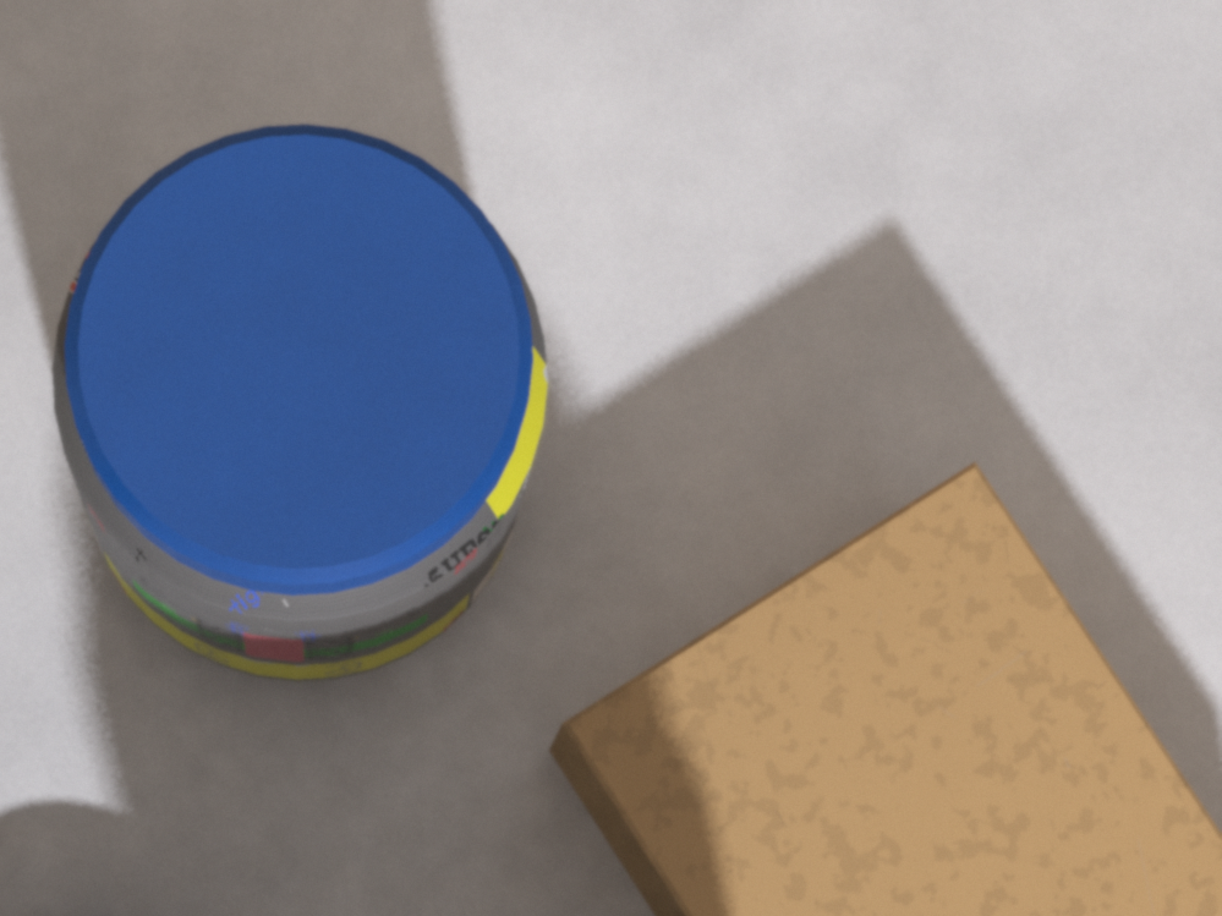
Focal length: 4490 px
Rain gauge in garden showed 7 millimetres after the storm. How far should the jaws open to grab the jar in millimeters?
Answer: 71
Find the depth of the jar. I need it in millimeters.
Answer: 622
